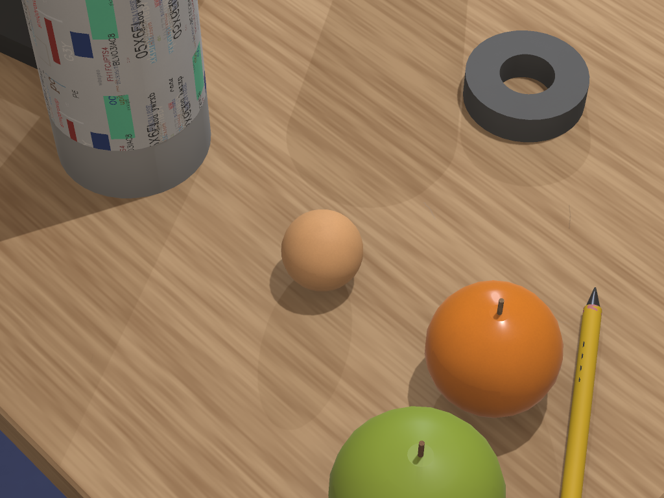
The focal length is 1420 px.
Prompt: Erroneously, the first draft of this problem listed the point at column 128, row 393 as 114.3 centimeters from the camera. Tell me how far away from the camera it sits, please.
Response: 71.4 centimeters

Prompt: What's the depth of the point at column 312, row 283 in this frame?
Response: 72.9 centimeters

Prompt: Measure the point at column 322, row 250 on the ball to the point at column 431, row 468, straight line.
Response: 15.4 centimeters

